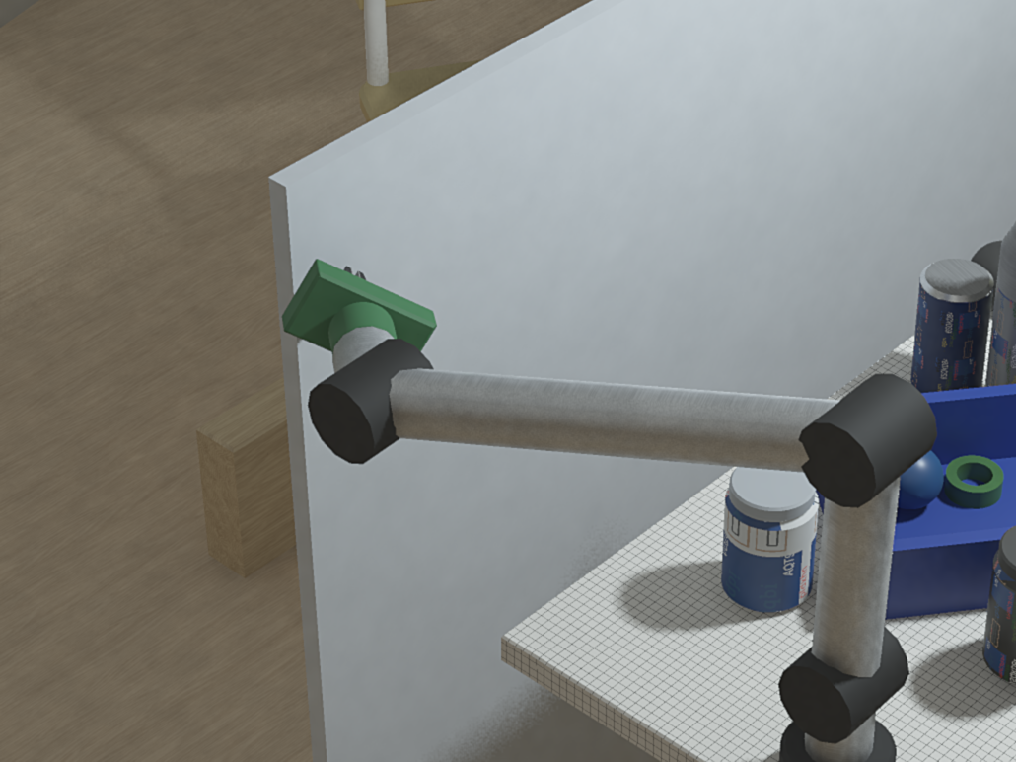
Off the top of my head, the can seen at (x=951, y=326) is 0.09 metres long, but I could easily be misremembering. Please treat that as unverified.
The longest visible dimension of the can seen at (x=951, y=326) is 0.12 metres.
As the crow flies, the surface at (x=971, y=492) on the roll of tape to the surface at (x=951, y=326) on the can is 0.16 metres.
